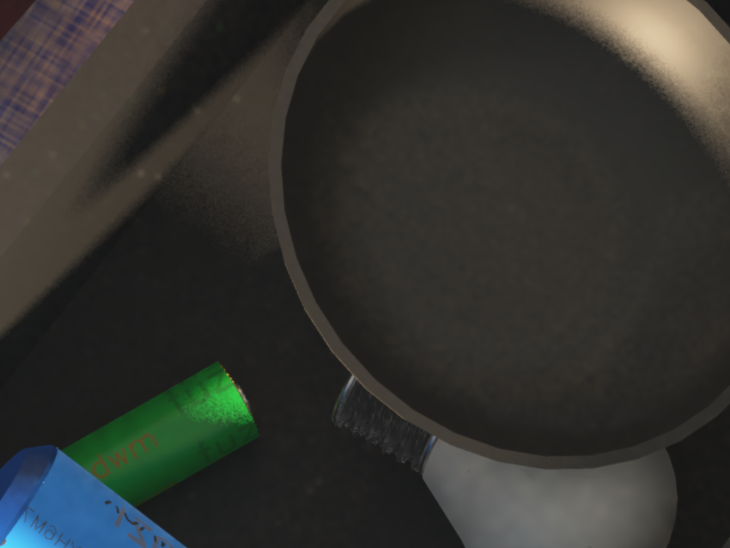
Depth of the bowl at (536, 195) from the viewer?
87 centimeters
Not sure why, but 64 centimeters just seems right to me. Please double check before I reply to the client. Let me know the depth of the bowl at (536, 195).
87 centimeters
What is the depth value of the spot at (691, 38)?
86 centimeters
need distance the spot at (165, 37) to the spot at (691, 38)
12 centimeters
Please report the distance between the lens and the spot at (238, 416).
88 centimeters
